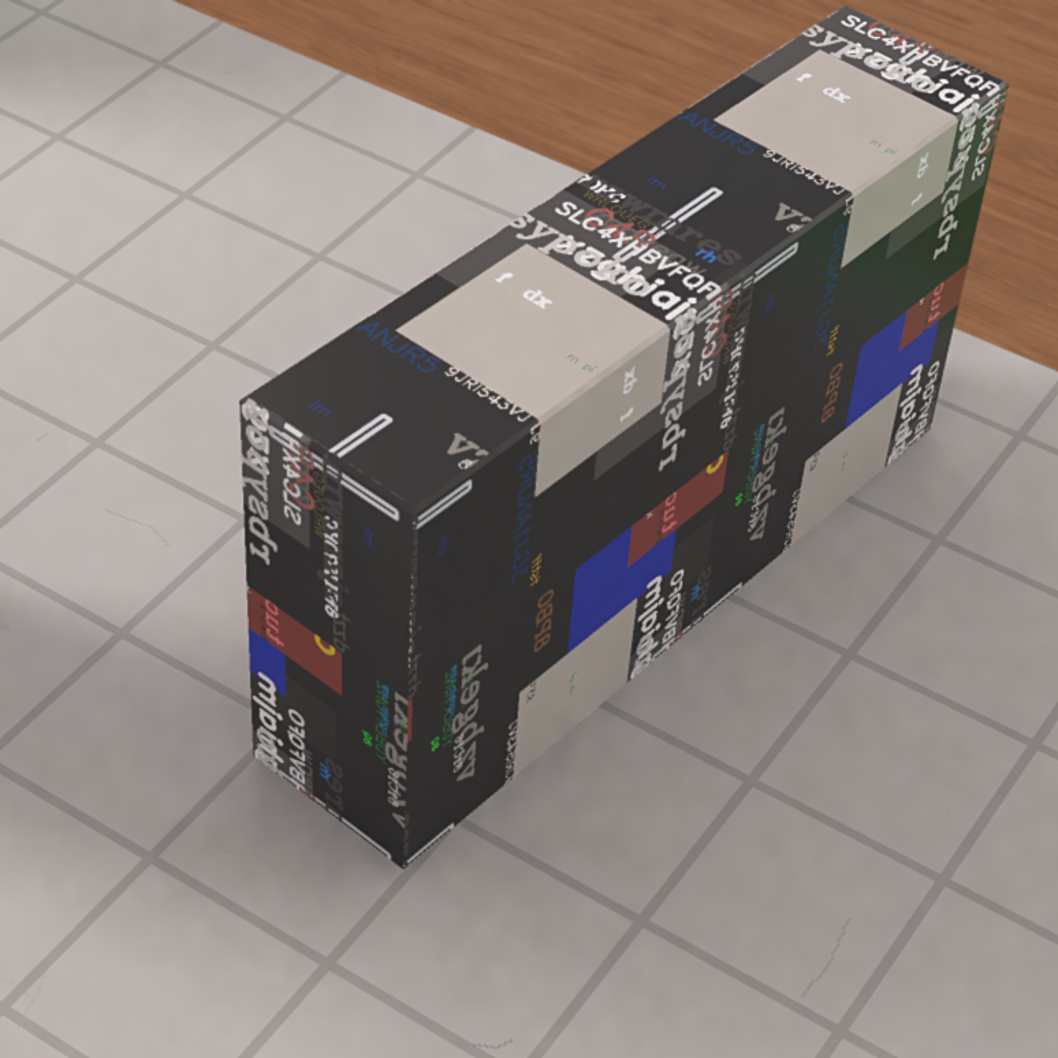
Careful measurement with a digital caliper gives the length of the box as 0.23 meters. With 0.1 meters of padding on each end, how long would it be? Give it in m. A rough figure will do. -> 0.43 meters
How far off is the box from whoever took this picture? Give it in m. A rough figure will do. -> about 0.51 meters
